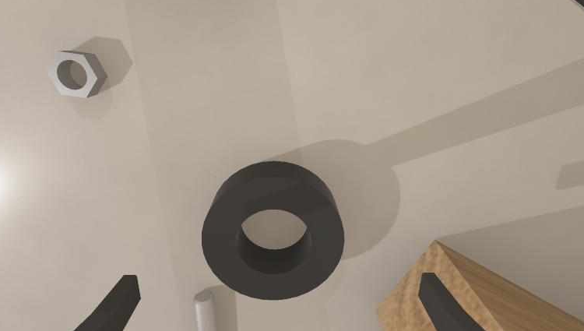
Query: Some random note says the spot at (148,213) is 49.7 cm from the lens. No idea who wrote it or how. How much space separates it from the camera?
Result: 16.1 cm
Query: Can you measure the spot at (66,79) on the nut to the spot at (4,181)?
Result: 5.9 cm
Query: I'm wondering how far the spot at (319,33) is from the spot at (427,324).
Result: 13 cm
